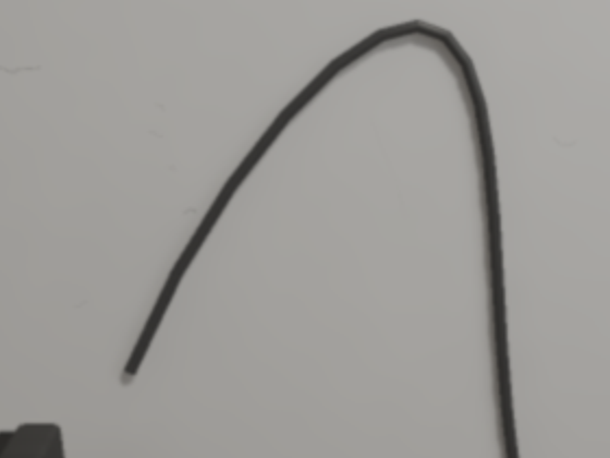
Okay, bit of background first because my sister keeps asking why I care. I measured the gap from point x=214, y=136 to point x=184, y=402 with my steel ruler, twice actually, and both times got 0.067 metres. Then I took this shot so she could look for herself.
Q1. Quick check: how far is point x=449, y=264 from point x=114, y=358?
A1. 0.086 metres

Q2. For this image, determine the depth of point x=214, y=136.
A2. 0.248 metres

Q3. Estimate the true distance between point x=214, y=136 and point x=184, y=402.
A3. 0.067 metres

